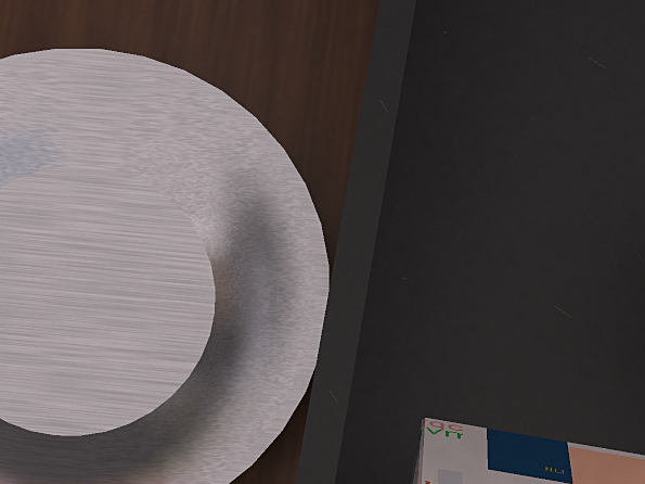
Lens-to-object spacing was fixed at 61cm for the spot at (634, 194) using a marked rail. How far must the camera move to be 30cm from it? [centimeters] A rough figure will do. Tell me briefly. That comes to 31cm.
